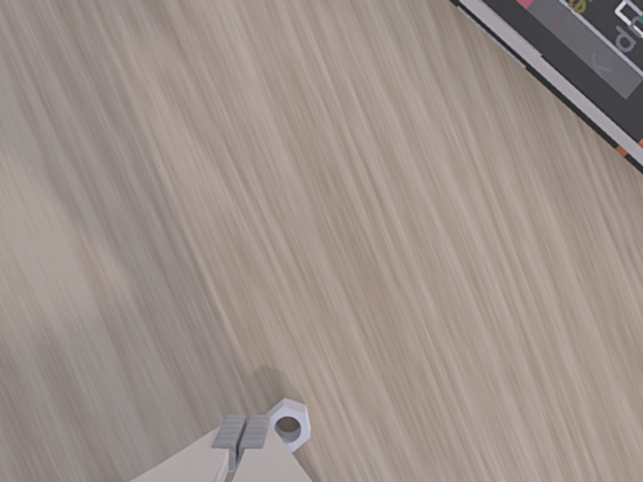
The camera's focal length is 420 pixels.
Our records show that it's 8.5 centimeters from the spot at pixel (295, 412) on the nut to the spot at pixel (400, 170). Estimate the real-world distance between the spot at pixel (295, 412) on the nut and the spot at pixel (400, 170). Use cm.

8.5 centimeters, going by the figure you gave.

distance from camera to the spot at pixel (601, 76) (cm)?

It's 12.9 centimeters away.

